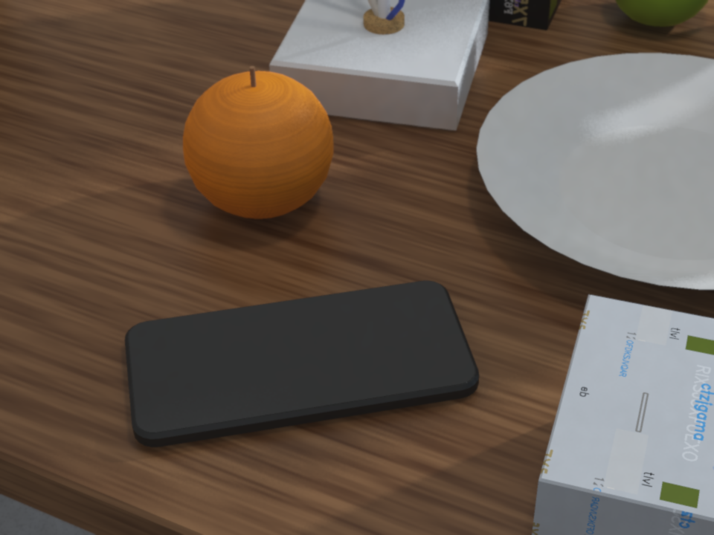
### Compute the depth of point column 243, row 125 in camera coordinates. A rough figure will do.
Approx. 57cm.

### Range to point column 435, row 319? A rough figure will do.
Approx. 55cm.

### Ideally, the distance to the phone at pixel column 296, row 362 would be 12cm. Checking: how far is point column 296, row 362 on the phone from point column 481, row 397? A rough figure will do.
Approx. 8cm.

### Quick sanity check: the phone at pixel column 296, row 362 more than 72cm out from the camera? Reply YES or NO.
NO.

